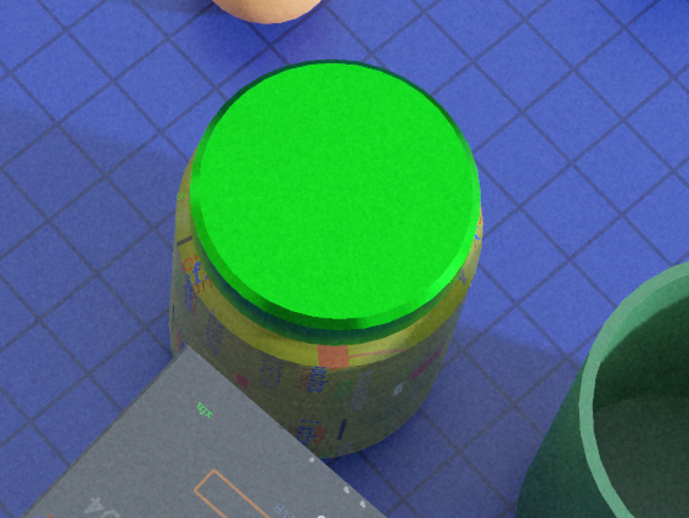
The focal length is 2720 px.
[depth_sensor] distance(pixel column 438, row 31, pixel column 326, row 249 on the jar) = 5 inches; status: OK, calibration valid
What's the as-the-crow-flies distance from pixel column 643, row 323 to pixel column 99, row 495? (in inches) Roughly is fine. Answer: 6 inches
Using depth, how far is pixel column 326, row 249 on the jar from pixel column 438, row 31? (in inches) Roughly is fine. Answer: 5 inches
